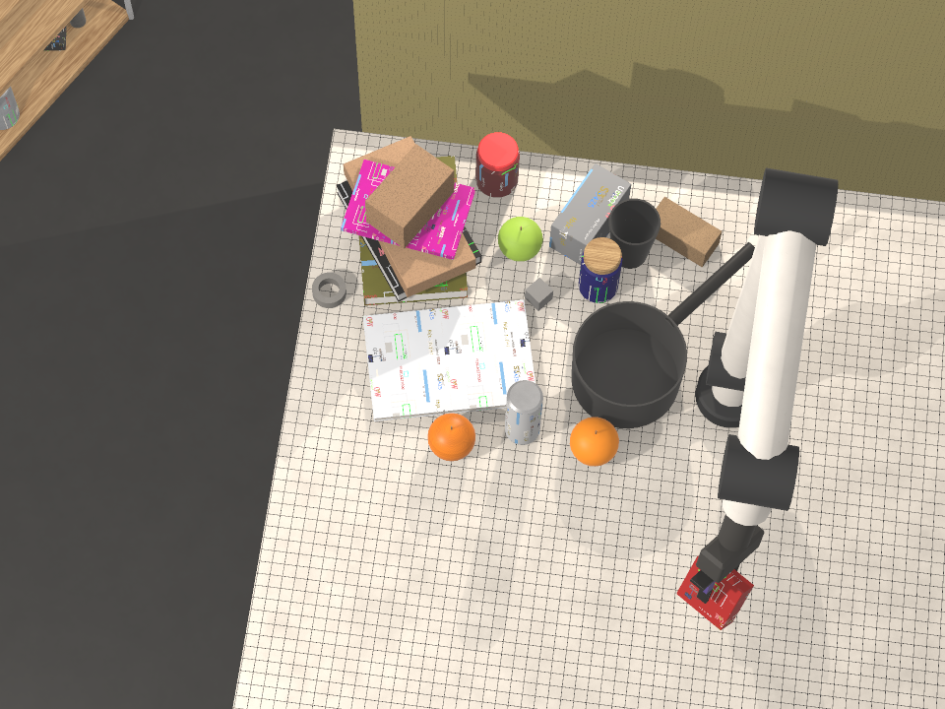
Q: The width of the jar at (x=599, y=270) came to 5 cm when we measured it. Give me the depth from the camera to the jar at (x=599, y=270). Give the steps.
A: True span ≈ 5.0 cm (your figure)
Edges: (581, 267), (619, 272)
Span in pixels = √((619 - 581)² + (272 - 267)²) = 38 px
Focal length ≈ 2320 px
Depth = focal length · true span / span in pixels = 2320 · 5.0 / 38 = 305.3 cm
